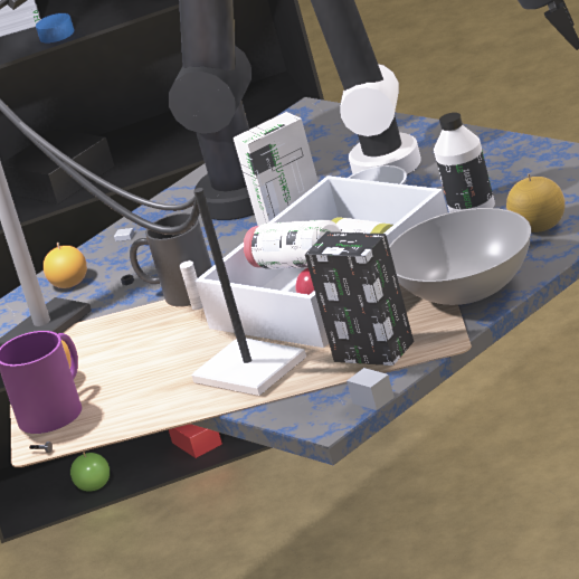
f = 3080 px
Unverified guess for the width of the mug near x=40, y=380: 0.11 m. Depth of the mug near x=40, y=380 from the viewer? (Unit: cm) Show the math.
Actual span ≈ 10.0 cm
Opposite edges: (7, 393), (77, 369)
Apparent span = sqrt((77 - 7)^2 + (393 - 369)^2) = 74 px
Distance from the camera = focal length * actual span / apparent span = 3080 * 10.0 / 74 = 416.2 cm
